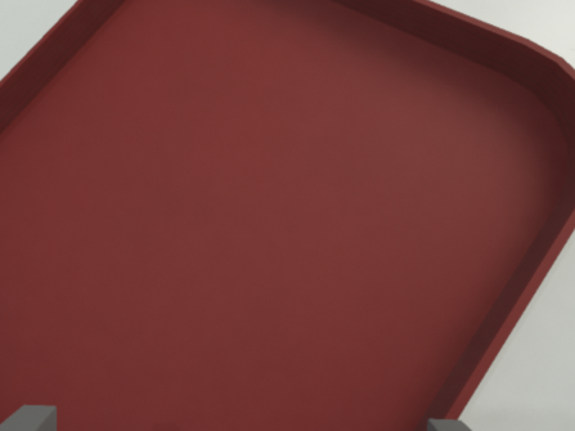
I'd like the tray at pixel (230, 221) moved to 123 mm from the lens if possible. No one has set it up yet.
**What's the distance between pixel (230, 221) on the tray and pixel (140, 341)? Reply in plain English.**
From pixel (230, 221) on the tray to pixel (140, 341) it is 60 mm.

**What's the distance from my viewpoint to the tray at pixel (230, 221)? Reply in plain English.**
The tray at pixel (230, 221) has a depth from the camera of 158 mm.

